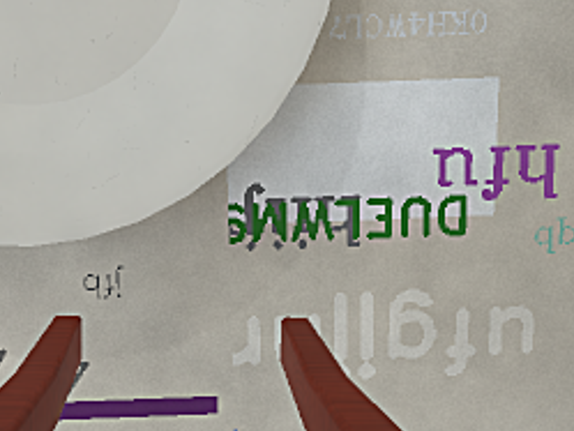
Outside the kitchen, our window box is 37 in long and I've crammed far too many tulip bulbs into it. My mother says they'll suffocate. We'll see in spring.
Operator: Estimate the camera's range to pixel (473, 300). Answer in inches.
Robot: The camera is separated from pixel (473, 300) by 7.8 in.
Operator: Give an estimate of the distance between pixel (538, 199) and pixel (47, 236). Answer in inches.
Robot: From pixel (538, 199) to pixel (47, 236) it is 6.1 in.
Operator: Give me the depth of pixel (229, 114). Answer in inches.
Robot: The depth of pixel (229, 114) is 5.9 in.
